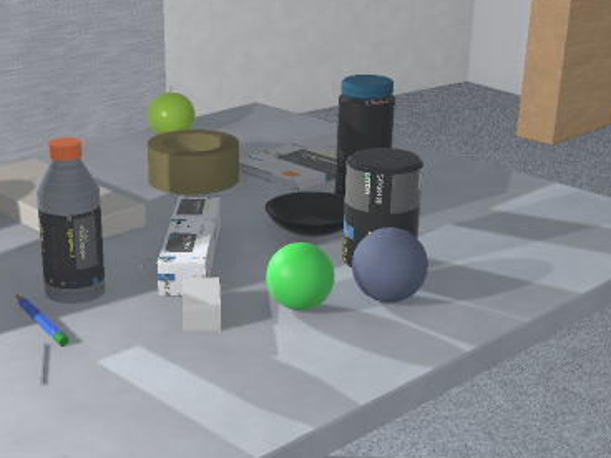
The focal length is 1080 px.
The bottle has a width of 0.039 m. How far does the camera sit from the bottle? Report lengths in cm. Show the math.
True size = 3.9 cm (from the question)
Edge pixels: (40, 222), (100, 218)
Size in pixels = √((100 - 40)² + (222 - 218)²) = 60 px
Depth = focal length × true size / size in pixels = 1080 × 3.9 / 60 = 70.2 cm
